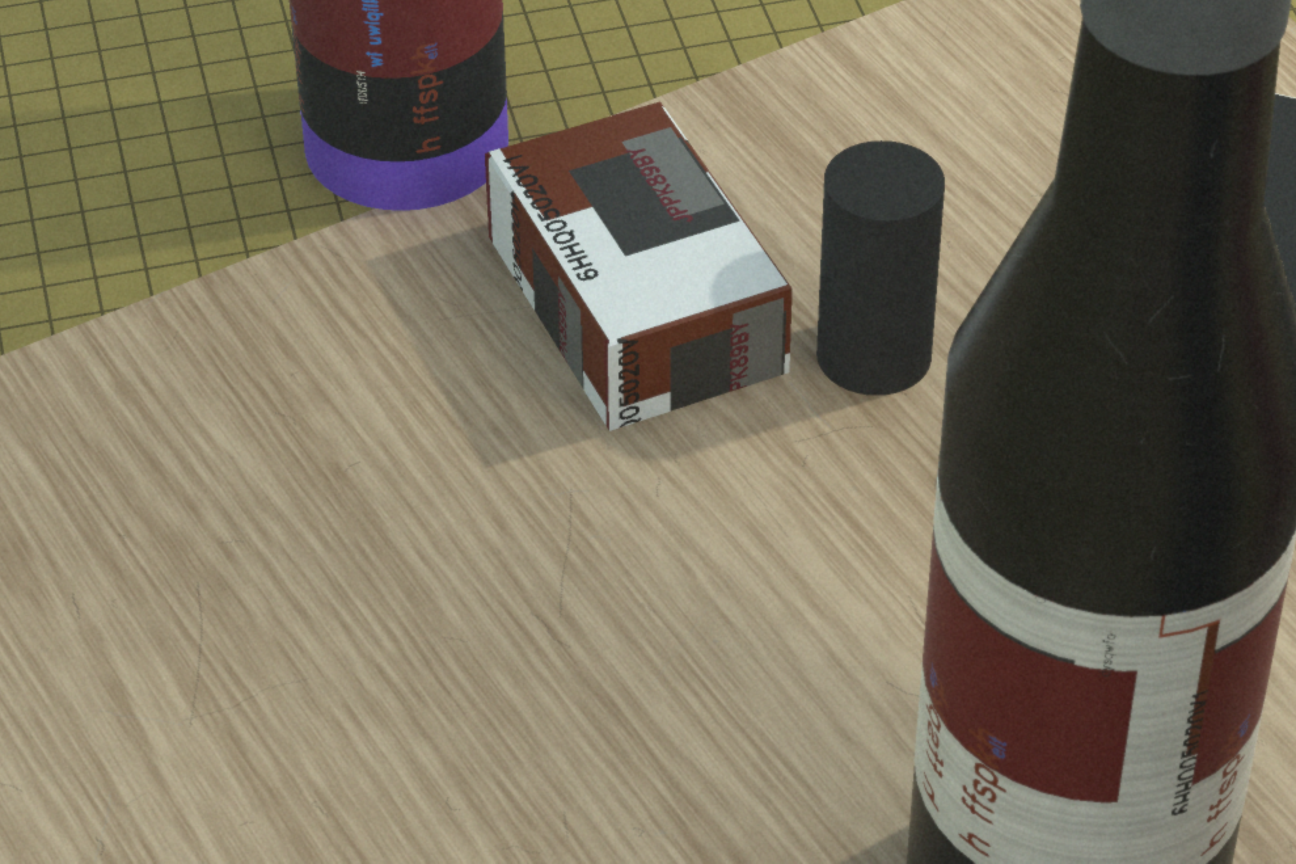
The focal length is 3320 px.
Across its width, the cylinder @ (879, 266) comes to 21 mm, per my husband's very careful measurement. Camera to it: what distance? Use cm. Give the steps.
Actual span: about 2.1 cm (as stated)
Edge pixels: (821, 264), (937, 271)
Span in pixels = sqrt((937 - 821)^2 + (271 - 264)^2) = 116 px
Distance from the camera = focal length * actual span / span in pixels = 3320 * 2.1 / 116 = 60.1 cm
